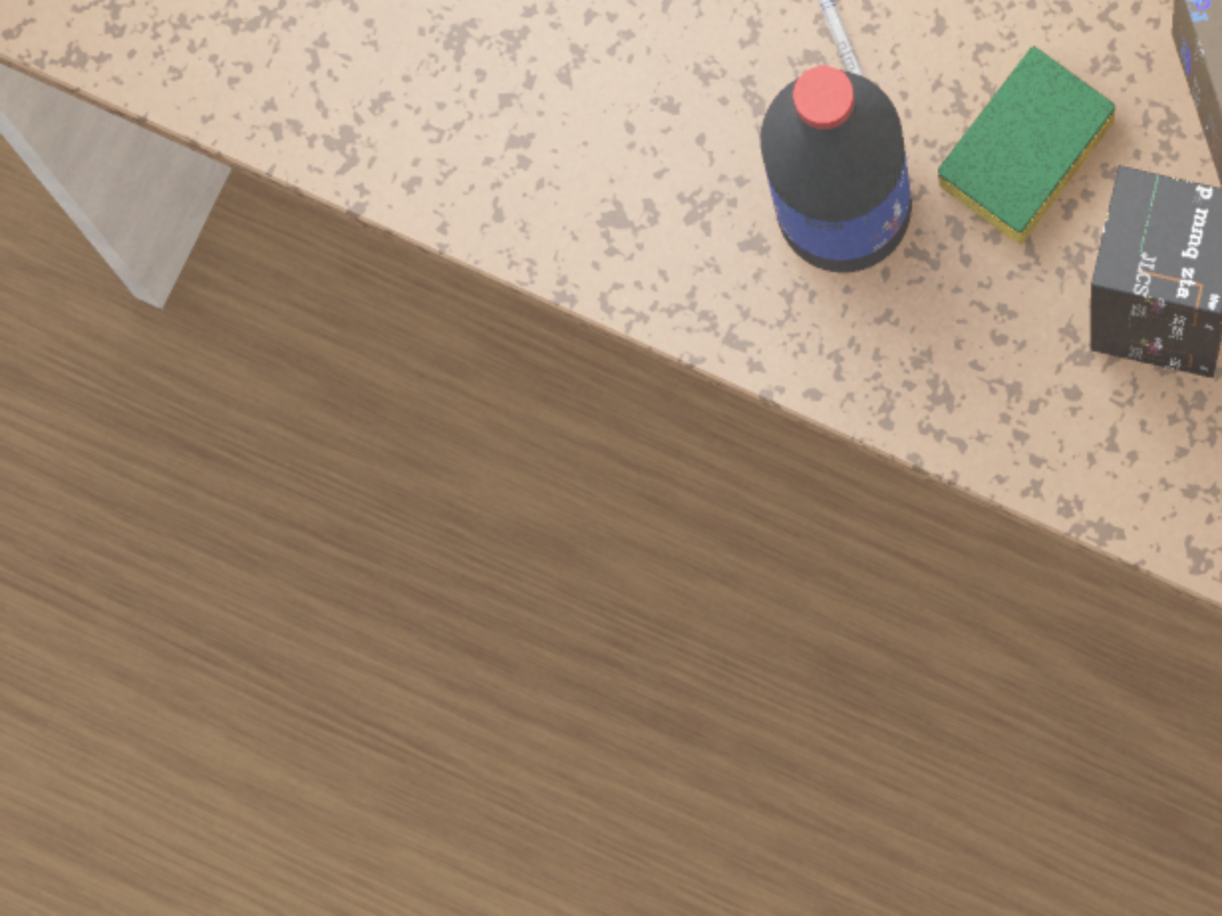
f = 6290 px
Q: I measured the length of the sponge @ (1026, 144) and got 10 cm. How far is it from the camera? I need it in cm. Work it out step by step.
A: Physical size = 10.0 cm (your figure)
Edge pixels: (976, 211), (1076, 78)
Size in the image = √((1076 − 976)² + (211 − 78)²) = 166 px
Depth = focal length × physical size / size in the image = 6290 × 10.0 / 166 = 378.9 cm
